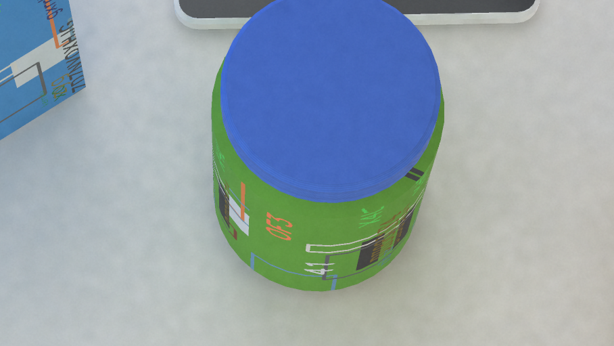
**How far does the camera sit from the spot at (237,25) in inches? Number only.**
29.1

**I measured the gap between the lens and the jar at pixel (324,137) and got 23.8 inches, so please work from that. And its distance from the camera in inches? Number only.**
23.8

